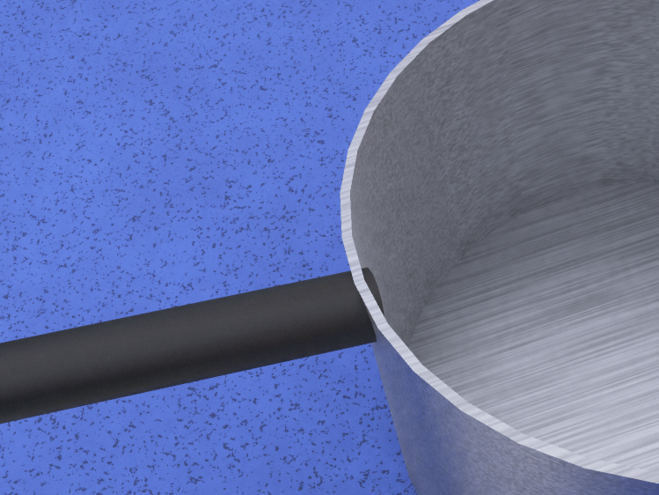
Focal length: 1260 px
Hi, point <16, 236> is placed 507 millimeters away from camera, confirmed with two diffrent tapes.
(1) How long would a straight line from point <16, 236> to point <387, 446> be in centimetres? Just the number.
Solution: 18.3
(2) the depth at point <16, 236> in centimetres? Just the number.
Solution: 50.7
